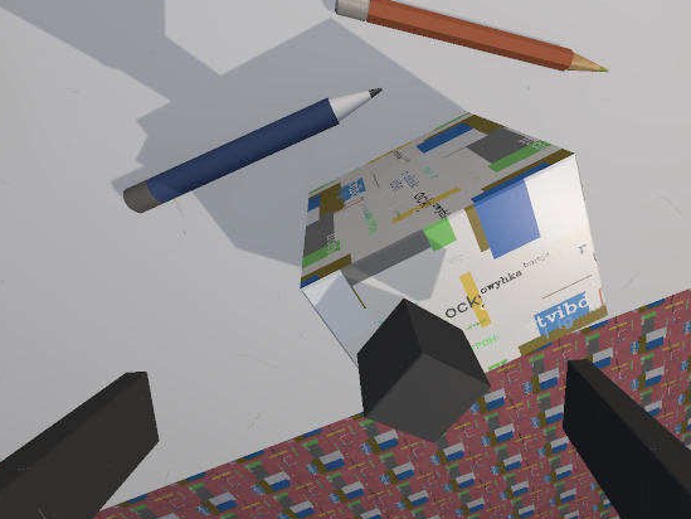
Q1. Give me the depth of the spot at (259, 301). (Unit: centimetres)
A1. 23.3

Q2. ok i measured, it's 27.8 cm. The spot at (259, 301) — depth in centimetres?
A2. 27.8

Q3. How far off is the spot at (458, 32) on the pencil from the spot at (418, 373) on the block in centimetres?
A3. 17.6

